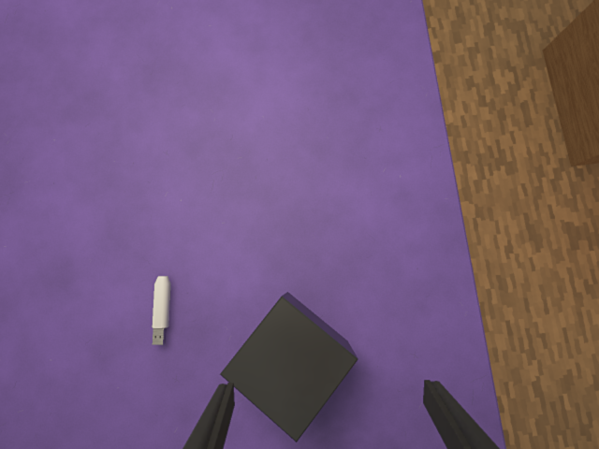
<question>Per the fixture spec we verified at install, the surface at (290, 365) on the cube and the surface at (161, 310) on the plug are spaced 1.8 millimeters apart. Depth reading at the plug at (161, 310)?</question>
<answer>Depth: 248 millimeters.</answer>
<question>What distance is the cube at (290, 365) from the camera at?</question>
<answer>193 millimeters.</answer>
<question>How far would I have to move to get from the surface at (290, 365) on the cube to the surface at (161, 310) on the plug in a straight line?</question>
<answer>1.8 millimeters can't be right. It looks like about 114 millimeters.</answer>
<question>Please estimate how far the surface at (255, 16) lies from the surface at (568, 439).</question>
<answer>Close to 1487 millimeters.</answer>
